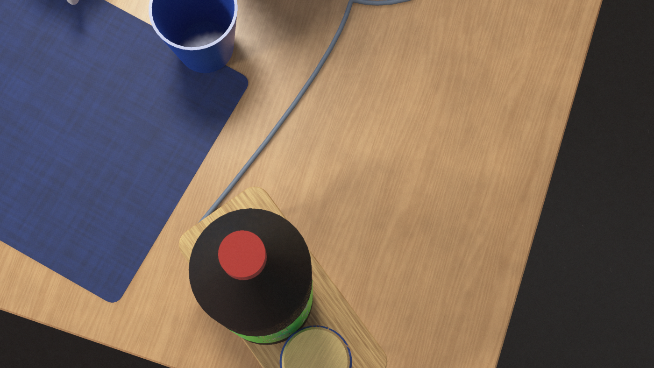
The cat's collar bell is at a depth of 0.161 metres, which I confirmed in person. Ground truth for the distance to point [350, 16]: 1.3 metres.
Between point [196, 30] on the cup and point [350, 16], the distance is 0.209 metres.
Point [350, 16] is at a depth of 1.3 metres.
